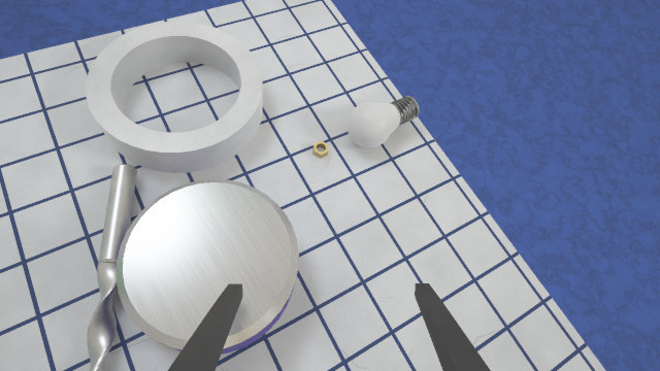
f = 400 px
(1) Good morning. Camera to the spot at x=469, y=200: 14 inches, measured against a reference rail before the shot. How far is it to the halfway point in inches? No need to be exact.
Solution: 7 inches
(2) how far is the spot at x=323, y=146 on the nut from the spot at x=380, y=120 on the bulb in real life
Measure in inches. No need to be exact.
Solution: 2 inches
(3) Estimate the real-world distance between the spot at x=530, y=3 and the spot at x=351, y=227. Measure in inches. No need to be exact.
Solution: 102 inches
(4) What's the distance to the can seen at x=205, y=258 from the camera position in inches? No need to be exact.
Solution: 10 inches
